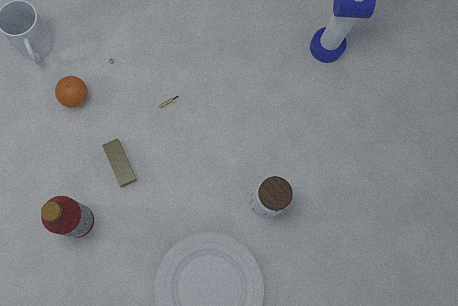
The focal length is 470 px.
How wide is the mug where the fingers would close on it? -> 7.7 centimeters.
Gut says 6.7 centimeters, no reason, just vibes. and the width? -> 7.7 centimeters.
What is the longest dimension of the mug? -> 13.2 centimeters.
